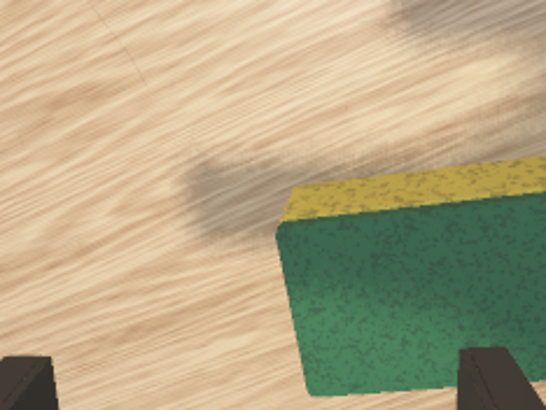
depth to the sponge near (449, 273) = 6.3 inches.
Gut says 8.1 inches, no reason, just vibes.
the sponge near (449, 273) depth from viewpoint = 6.3 inches.
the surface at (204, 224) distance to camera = 8.3 inches.
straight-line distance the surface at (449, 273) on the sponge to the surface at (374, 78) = 2.6 inches.
